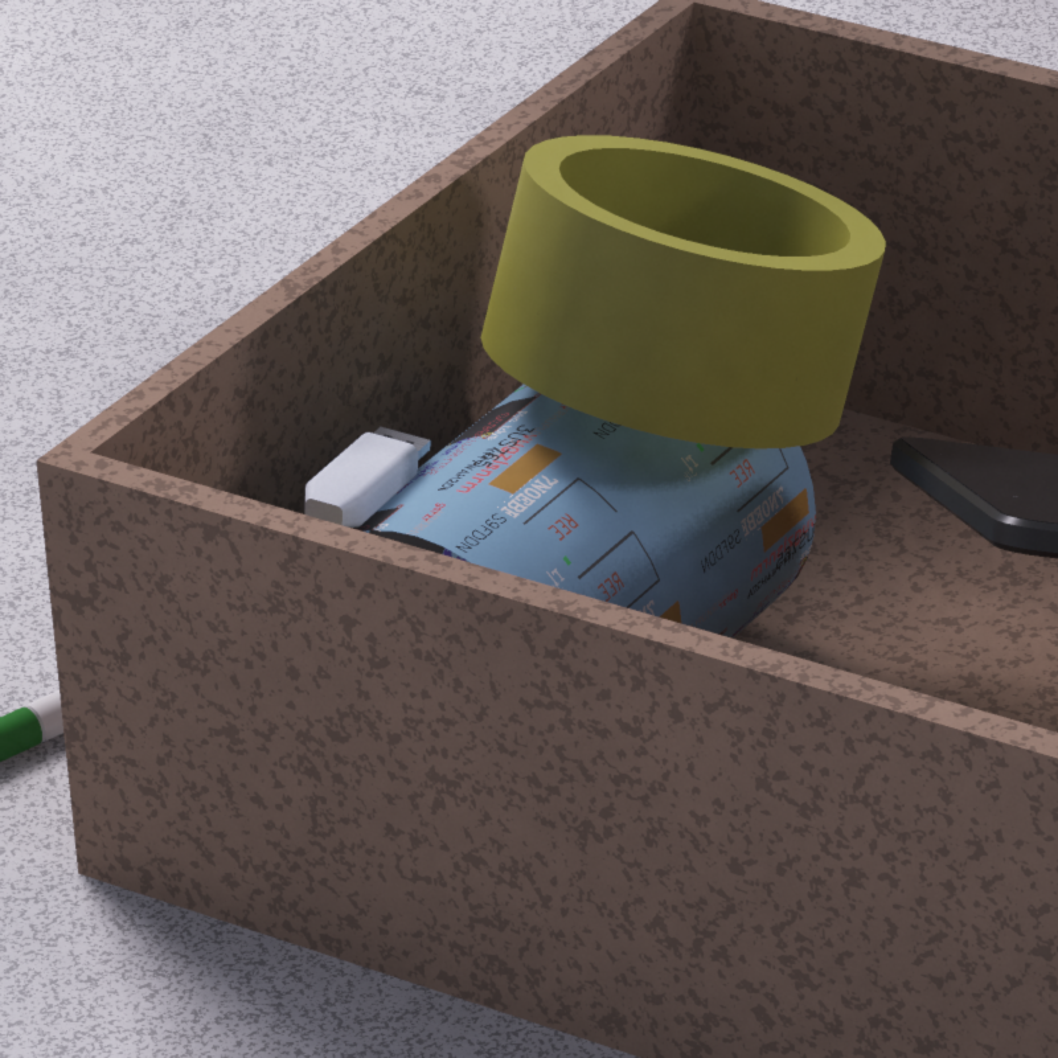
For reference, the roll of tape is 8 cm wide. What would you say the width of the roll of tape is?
8 cm
